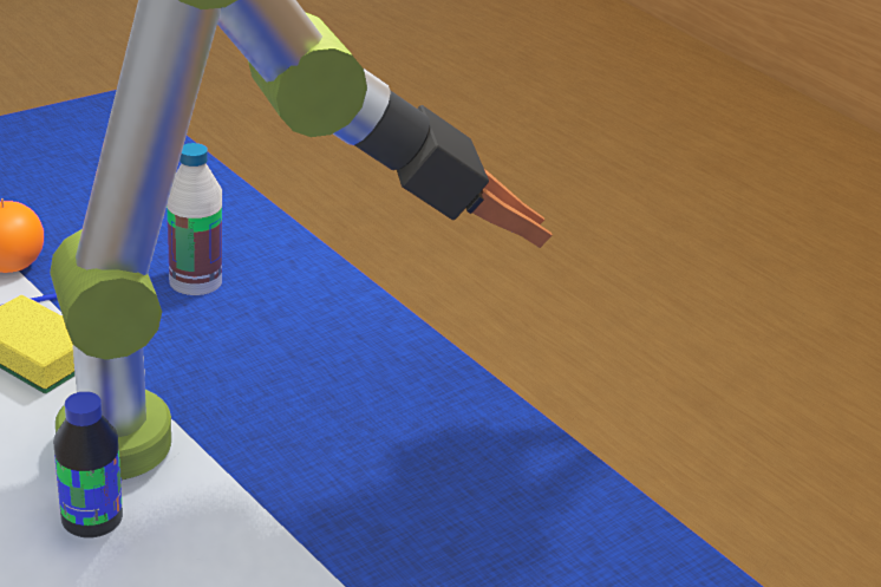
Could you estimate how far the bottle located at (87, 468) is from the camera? 1.039 m
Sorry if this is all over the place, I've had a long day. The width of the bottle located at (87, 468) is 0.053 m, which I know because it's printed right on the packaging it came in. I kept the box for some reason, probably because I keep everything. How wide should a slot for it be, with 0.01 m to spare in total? 0.063 m
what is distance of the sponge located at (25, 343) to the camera 1.265 m
